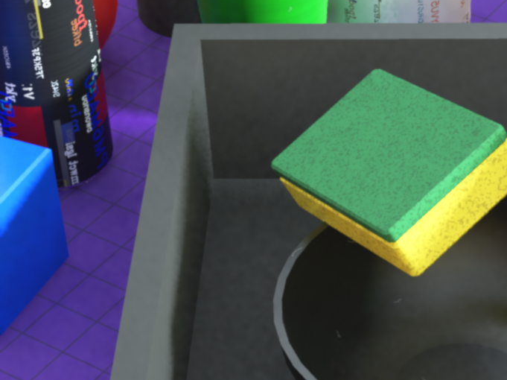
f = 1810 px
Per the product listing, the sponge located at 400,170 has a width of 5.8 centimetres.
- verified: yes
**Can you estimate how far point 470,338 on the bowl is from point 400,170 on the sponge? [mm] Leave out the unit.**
78

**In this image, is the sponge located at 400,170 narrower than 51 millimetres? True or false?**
False.

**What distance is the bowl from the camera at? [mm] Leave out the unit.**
618

